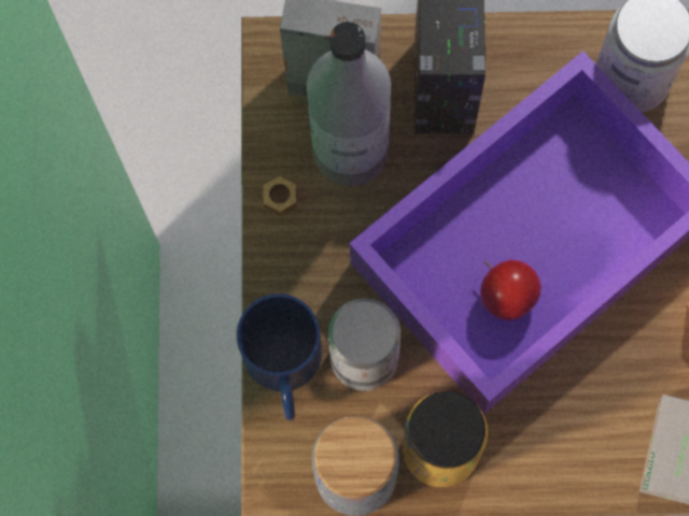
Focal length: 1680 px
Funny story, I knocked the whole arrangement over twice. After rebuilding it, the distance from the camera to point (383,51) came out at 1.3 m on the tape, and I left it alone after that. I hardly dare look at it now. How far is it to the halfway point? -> Going by the figure you gave, it's 0.65 m.
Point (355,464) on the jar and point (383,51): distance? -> Straight line: 0.35 m.
